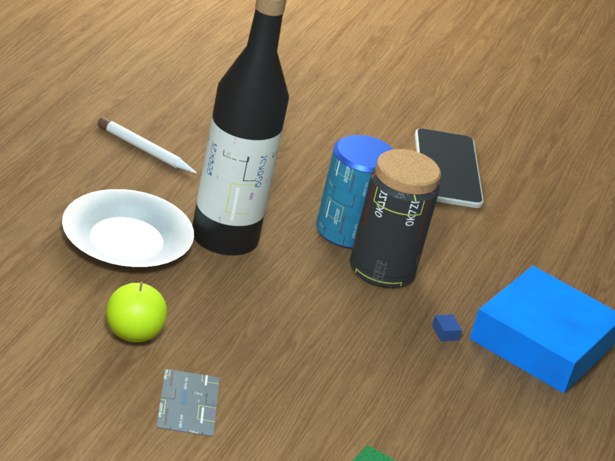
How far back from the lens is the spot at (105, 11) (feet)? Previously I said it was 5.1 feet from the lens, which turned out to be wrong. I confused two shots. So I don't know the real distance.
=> 7.1
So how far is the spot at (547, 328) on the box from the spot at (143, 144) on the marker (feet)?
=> 1.7
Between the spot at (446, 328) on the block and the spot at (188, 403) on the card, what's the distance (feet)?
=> 1
